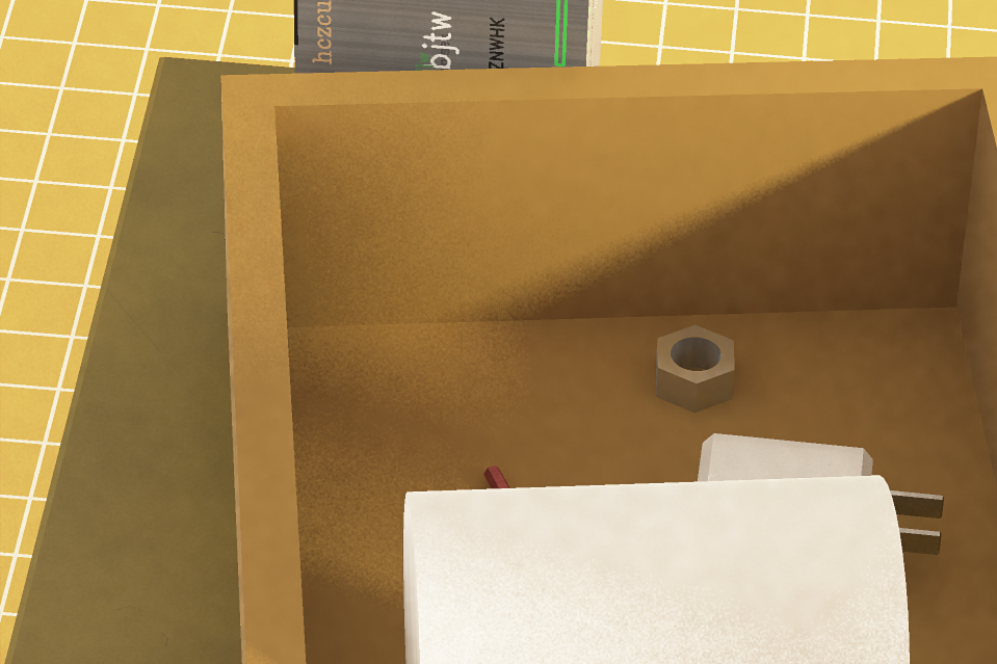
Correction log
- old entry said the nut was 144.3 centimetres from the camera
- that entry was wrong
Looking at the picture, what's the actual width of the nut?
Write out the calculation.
Depth ≈ 111.9 cm
Edges: (656, 368), (734, 368)
Span in pixels = 734 − 656 = 78 px
Focal length ≈ 4470 px
Real span = depth × span in pixels ÷ focal length = 111.9 × 78 ÷ 4470 = 2.0 cm
